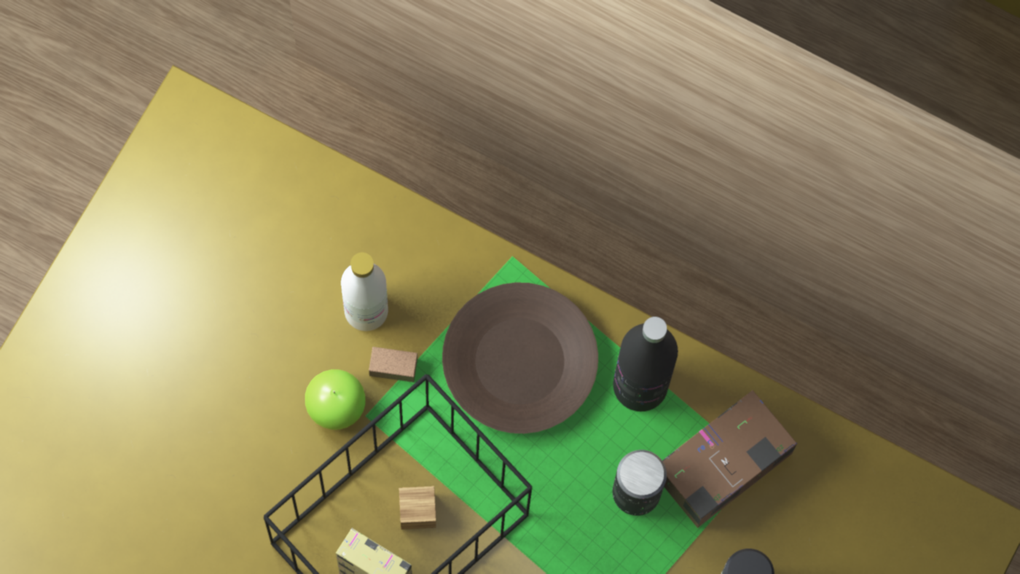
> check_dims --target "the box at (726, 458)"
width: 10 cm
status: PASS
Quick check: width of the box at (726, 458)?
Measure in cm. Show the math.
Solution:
Actual size ≈ 10.0 cm (your figure)
So the width is 10.0 cm.
